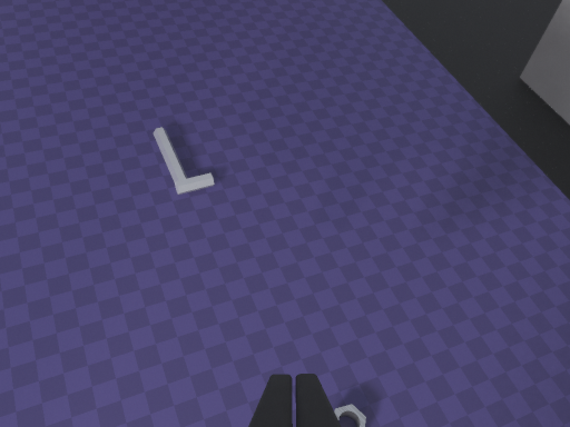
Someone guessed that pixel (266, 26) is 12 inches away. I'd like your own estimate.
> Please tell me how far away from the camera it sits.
The depth is 15.6 inches.
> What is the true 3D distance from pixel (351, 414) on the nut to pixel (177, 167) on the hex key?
Straight line: 6.1 inches.
